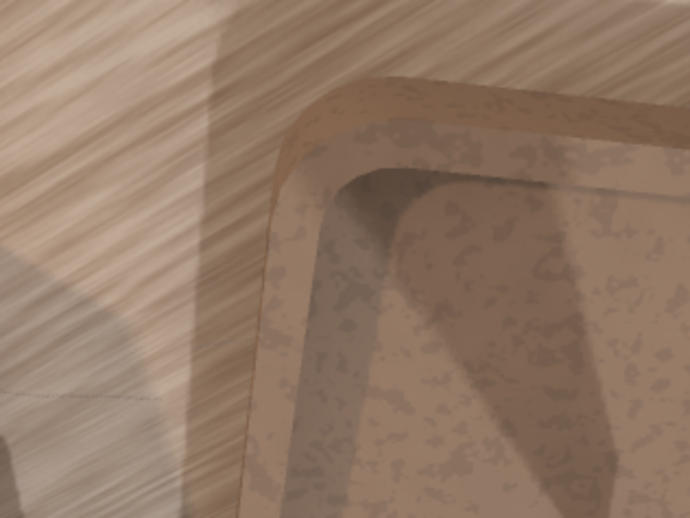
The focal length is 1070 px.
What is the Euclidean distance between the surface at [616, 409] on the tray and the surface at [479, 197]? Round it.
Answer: around 0.03 m
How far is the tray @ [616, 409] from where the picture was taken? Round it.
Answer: around 0.12 m
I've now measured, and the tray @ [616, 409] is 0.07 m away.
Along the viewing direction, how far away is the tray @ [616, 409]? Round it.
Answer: 0.07 m
